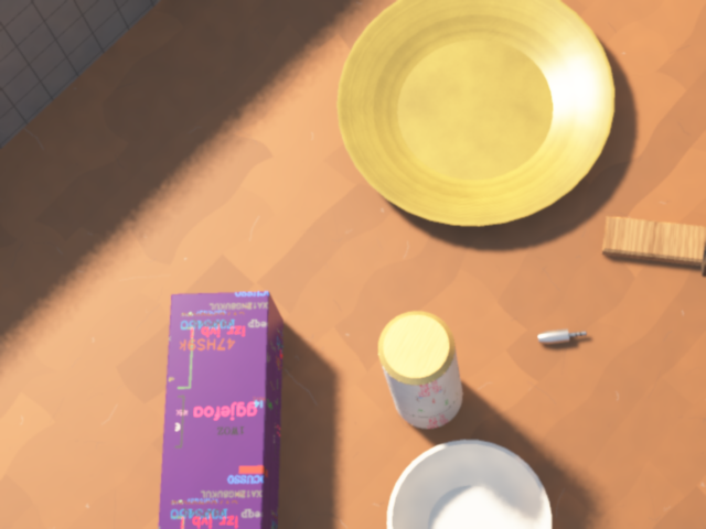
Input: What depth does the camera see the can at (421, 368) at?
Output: 38.7 inches.
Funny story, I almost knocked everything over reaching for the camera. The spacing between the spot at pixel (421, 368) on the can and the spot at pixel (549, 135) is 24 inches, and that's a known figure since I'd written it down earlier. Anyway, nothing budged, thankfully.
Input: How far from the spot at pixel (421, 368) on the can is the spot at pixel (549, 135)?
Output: 24 inches.
